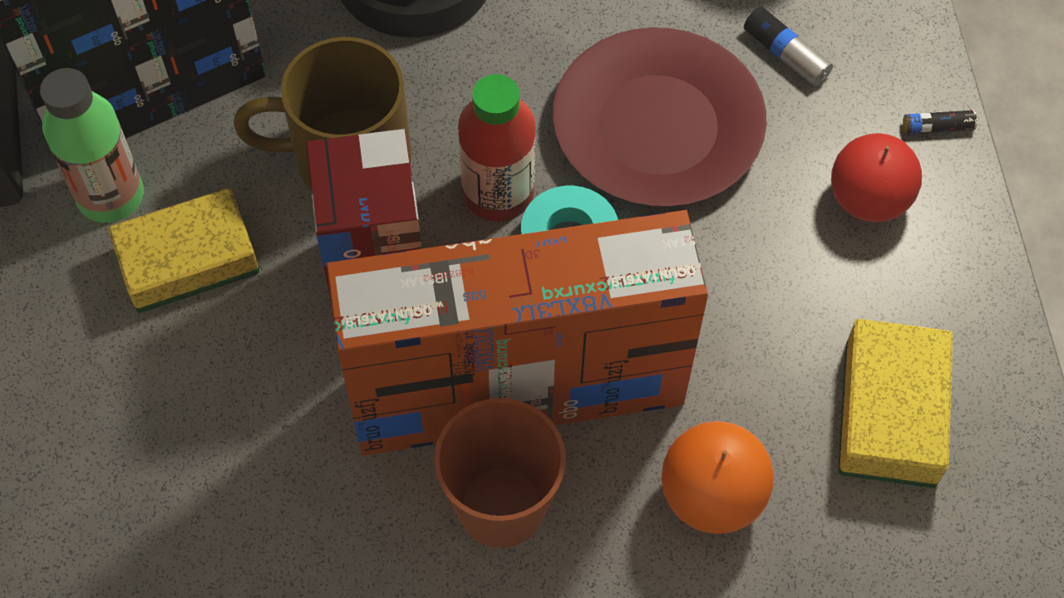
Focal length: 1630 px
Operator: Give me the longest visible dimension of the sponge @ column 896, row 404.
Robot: Roughly 10 centimetres.
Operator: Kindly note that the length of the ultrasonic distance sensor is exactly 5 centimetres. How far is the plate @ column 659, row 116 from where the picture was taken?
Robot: Roughly 117 centimetres.
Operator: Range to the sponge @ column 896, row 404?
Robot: Roughly 103 centimetres.
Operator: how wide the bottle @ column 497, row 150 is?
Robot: Roughly 5 centimetres.
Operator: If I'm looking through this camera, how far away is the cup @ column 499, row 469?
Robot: Roughly 104 centimetres.
